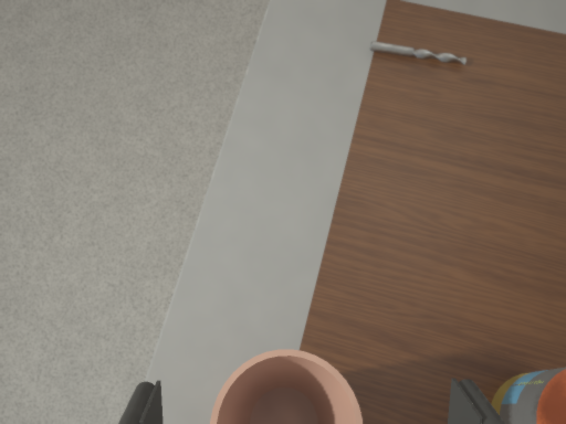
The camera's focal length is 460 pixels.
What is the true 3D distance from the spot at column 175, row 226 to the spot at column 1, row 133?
544 mm
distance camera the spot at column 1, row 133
1199 mm
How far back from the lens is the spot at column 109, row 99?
1244 mm
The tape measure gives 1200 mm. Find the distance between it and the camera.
1200 mm
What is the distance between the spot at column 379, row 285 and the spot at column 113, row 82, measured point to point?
1119 mm
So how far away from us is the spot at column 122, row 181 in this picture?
1106 mm
